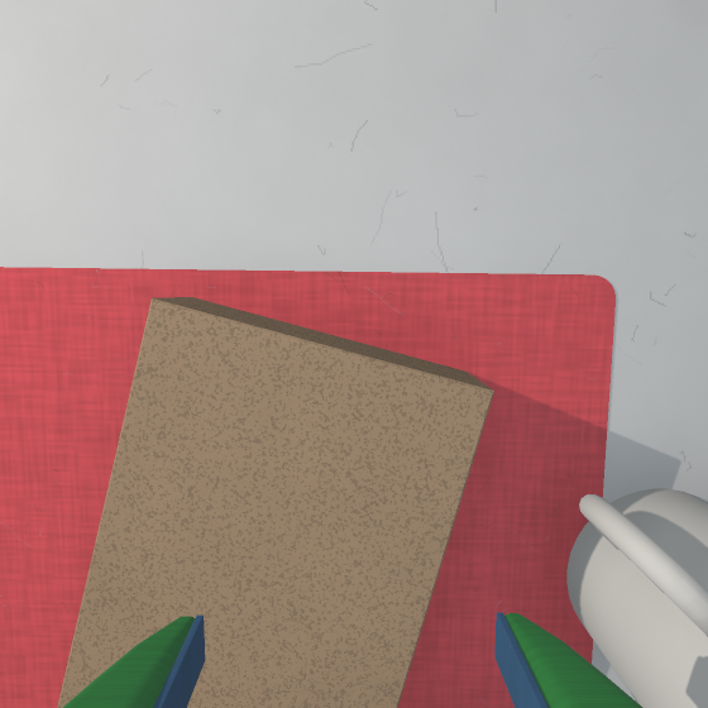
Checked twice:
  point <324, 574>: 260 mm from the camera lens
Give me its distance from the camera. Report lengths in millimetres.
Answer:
260 mm.
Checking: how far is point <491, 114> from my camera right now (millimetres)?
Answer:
About 300 mm.
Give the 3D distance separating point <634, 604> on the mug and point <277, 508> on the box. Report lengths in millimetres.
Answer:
About 175 mm.
